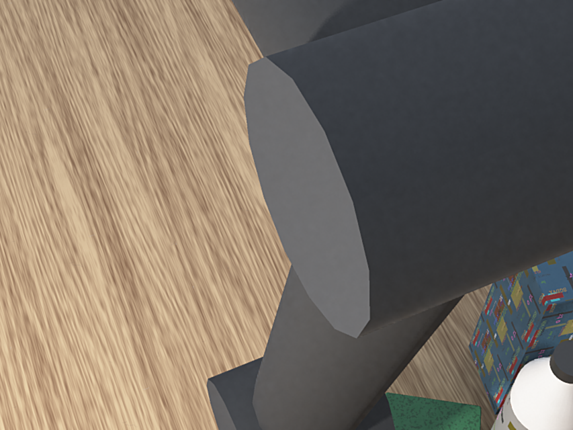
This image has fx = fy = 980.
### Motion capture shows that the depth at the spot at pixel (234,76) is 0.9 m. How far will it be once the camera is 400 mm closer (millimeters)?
500 mm

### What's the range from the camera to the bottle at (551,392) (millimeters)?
About 585 mm

